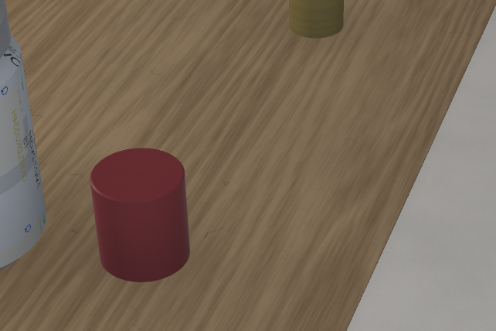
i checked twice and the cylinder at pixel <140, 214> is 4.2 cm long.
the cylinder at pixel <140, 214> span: 4.2 cm
